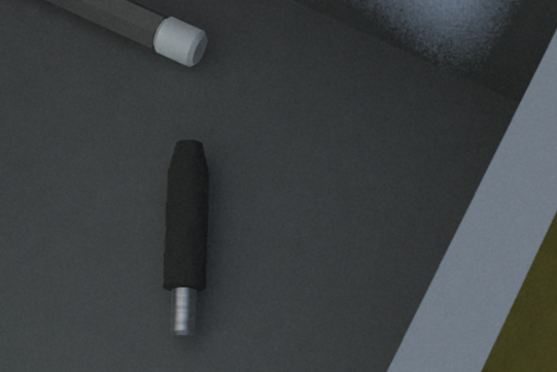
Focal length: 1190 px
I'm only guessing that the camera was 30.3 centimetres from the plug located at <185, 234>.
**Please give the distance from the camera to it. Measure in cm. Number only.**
25.8

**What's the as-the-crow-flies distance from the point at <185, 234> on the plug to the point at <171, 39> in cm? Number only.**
4.7

